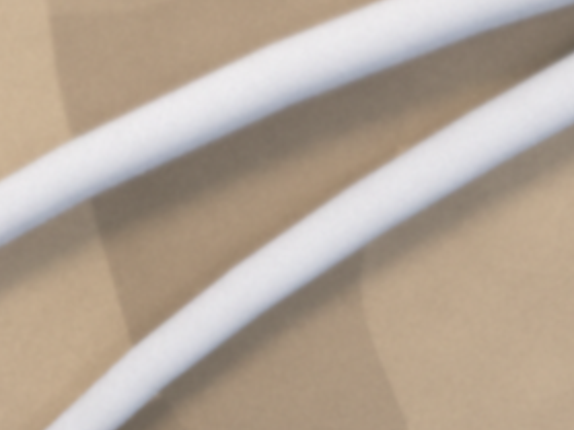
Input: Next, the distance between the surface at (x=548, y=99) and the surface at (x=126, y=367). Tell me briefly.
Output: They're about 55 mm apart.
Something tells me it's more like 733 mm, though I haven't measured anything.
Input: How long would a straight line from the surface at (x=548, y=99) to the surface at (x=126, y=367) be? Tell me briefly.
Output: About 55 mm, straight-line.
